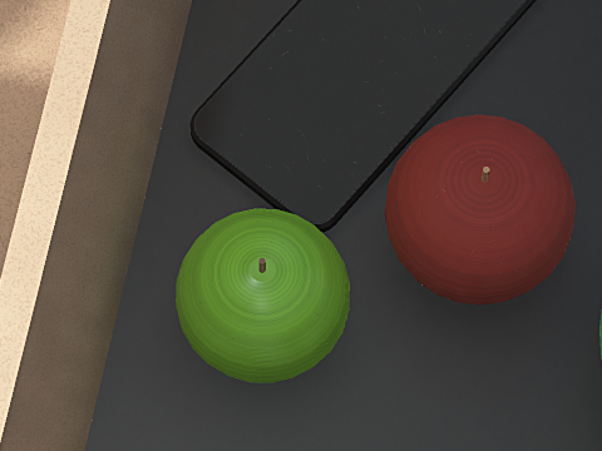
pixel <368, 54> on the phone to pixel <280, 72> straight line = 3.6 cm
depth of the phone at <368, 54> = 131.3 cm
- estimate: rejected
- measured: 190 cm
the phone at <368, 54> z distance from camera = 190 cm
